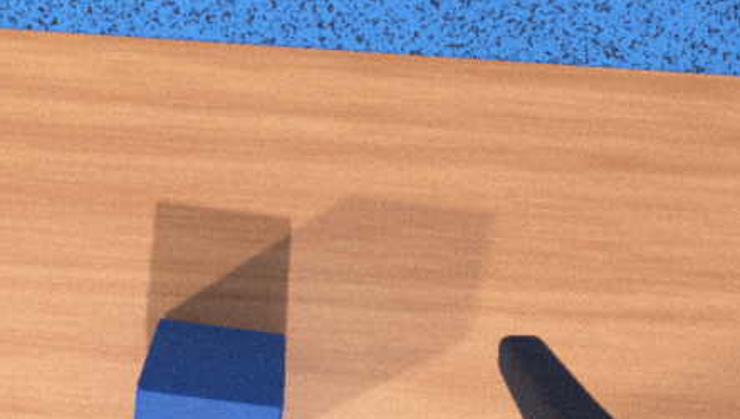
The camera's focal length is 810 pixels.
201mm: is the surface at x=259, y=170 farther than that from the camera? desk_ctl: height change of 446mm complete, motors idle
yes
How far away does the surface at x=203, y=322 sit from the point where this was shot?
roughly 257mm
